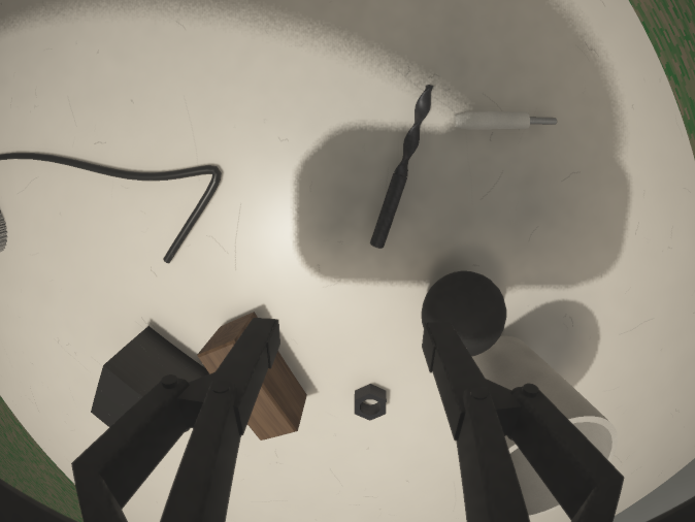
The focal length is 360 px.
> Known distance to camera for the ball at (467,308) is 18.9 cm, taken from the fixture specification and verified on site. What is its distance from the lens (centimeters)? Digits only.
18.9
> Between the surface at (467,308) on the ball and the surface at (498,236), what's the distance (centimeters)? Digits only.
6.7
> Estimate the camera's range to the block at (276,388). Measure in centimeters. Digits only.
23.2
